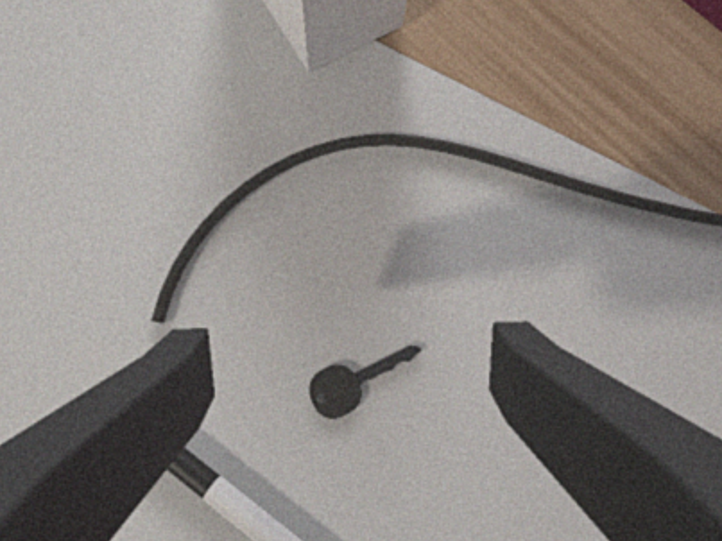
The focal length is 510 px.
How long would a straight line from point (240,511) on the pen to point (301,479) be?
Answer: 0.024m
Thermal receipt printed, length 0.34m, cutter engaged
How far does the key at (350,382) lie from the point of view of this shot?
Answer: 0.195m
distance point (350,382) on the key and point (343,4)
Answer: 0.148m
